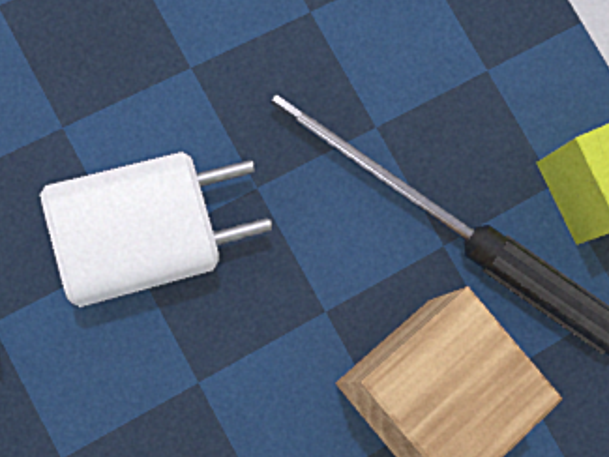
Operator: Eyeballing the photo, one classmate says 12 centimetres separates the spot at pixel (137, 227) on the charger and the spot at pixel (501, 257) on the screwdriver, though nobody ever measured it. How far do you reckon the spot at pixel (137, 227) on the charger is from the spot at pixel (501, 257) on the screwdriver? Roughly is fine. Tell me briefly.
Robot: My estimate is 11 centimetres.
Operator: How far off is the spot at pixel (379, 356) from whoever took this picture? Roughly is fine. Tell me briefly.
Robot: About 26 centimetres.
